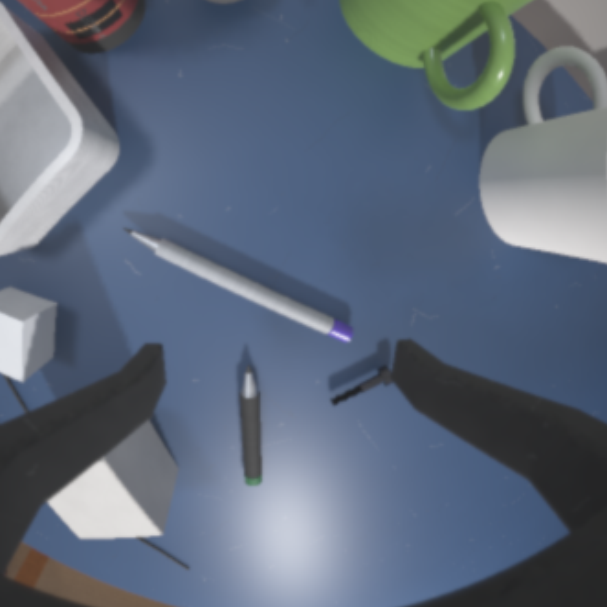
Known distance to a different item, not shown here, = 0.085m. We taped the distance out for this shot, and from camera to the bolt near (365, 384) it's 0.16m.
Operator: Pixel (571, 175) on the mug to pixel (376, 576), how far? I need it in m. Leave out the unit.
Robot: 0.309
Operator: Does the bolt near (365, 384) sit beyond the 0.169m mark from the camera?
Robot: Nope
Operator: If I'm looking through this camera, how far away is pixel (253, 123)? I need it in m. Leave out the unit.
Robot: 0.126
